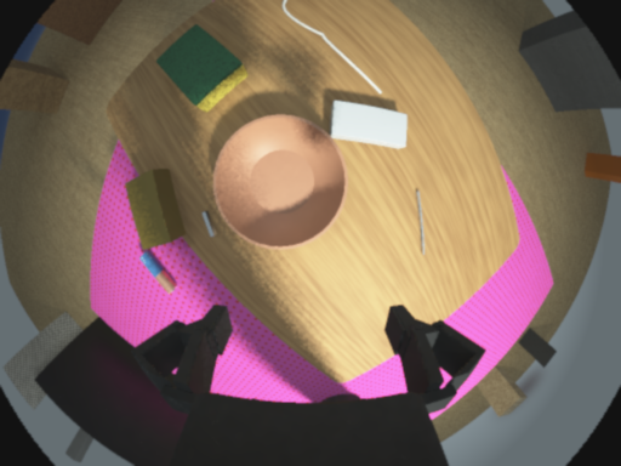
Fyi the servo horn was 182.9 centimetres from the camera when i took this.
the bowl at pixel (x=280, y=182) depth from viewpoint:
22.3 centimetres
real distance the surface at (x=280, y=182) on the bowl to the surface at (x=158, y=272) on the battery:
20.4 centimetres
